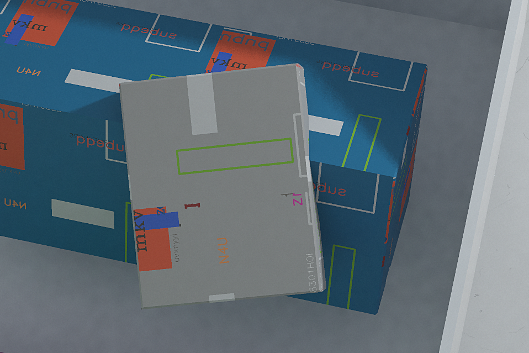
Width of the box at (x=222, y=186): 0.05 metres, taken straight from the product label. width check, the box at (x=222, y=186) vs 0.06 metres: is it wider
No.
